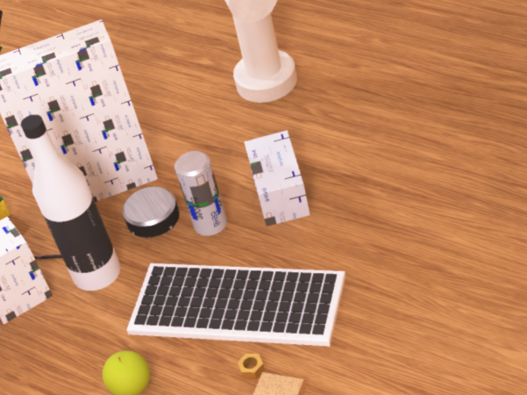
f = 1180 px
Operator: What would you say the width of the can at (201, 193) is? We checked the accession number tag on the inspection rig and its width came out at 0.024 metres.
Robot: 0.05 metres
